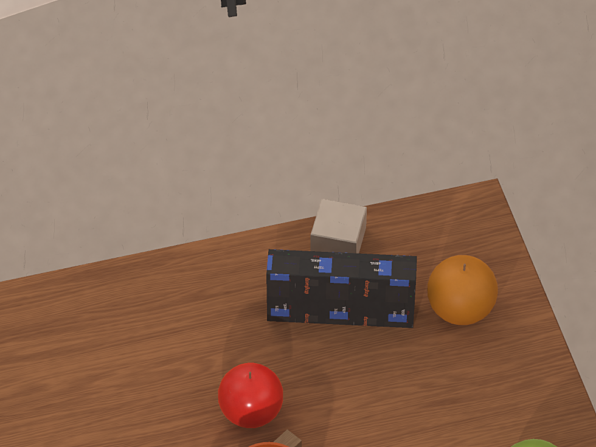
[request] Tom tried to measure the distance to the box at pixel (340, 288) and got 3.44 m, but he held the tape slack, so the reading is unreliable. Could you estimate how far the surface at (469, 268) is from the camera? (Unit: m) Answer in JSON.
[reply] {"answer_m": 2.76}
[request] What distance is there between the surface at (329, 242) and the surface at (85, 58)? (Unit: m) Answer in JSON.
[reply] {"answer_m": 1.26}
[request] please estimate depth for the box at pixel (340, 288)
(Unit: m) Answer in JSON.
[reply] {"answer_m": 2.75}
